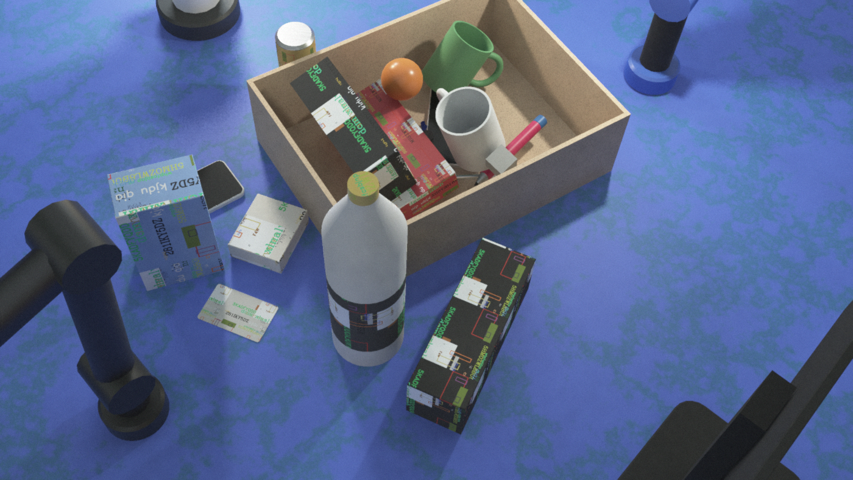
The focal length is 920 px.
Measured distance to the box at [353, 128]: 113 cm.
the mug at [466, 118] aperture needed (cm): 7
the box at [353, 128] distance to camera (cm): 113
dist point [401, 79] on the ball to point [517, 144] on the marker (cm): 18
